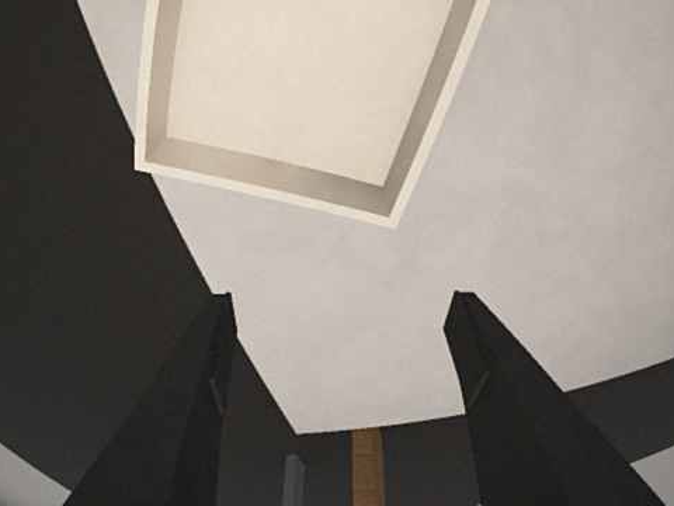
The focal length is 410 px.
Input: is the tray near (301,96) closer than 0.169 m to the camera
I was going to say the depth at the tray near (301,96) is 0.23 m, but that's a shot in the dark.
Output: no
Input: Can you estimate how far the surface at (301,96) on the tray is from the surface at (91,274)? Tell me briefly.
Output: Somewhere around 1.591 m.
